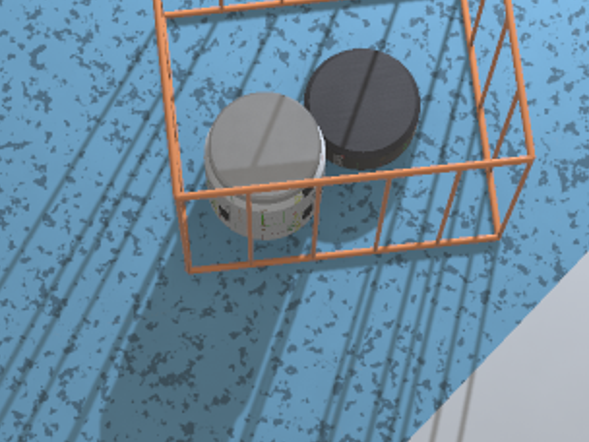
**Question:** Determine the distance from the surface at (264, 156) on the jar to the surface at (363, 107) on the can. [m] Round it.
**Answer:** 0.1

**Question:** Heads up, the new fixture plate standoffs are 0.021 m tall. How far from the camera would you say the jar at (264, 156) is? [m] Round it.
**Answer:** 1.3

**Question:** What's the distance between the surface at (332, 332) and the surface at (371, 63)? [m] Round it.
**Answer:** 0.2

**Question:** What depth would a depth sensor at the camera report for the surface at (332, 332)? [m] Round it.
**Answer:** 1.4

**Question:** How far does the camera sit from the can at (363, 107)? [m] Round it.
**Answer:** 1.4

